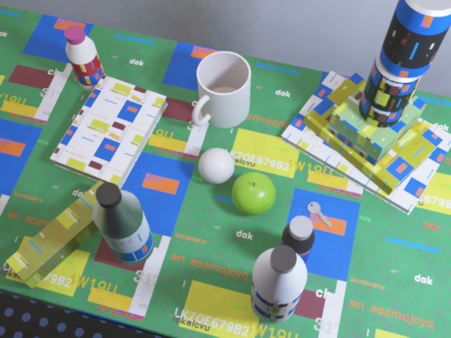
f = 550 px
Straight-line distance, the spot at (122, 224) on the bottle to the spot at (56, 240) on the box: 16 cm.
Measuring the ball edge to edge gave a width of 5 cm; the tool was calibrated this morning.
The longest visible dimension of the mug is 11 cm.
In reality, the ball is 5 cm wide.
